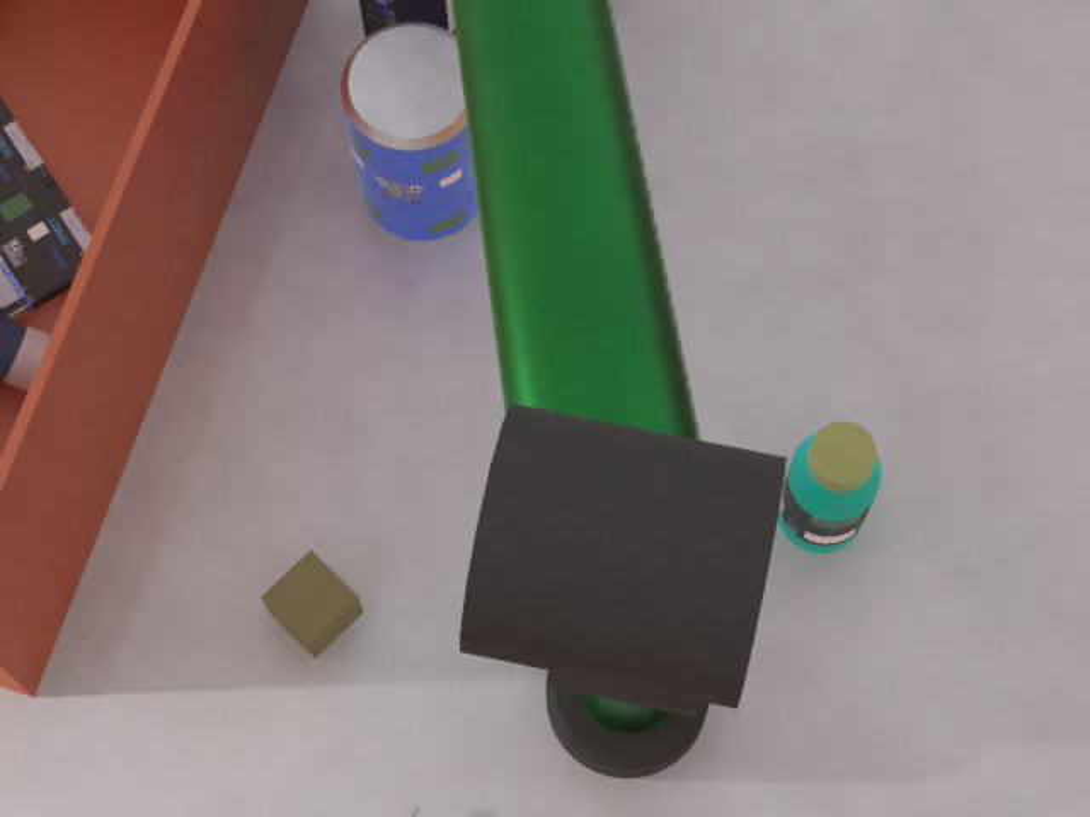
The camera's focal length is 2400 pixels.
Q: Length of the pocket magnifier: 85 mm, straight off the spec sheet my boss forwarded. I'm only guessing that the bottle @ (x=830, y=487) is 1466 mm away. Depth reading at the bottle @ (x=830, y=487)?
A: Depth: 1090 mm.
